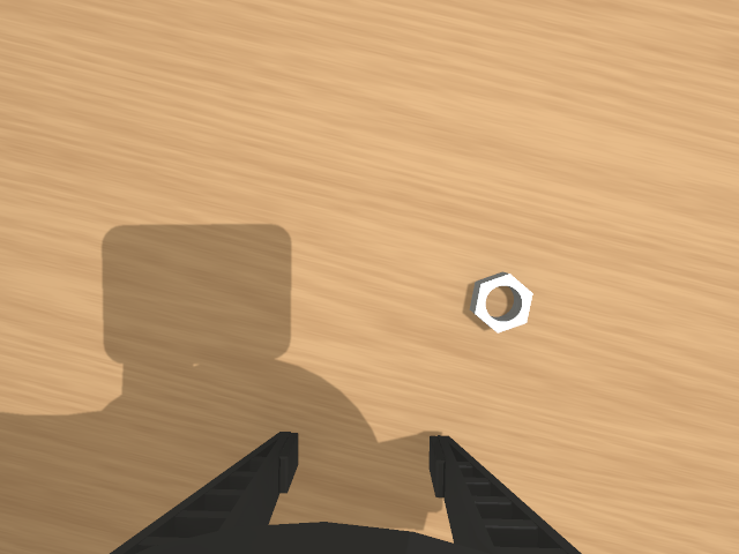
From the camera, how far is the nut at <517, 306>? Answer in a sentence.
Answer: The distance from the camera to the nut at <517, 306> is 114 millimetres.
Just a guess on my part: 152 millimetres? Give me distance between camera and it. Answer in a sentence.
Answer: The z-distance from the camera to the nut at <517, 306> is 114 millimetres.
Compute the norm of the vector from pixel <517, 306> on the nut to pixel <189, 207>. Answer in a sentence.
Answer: The distance from pixel <517, 306> on the nut to pixel <189, 207> is 87 millimetres.
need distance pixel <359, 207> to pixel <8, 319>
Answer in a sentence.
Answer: A straight line from pixel <359, 207> to pixel <8, 319> would be 97 millimetres long.
